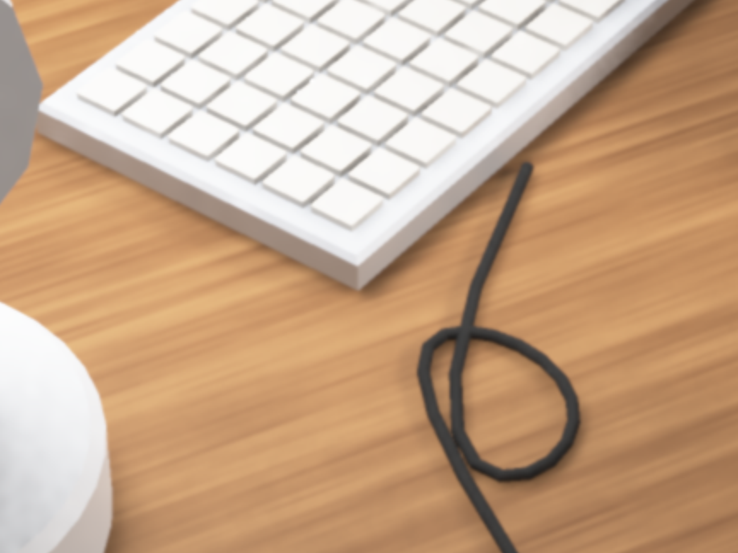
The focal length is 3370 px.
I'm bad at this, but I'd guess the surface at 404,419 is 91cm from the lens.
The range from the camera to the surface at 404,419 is 99.3cm.
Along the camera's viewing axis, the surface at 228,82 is 109cm out.
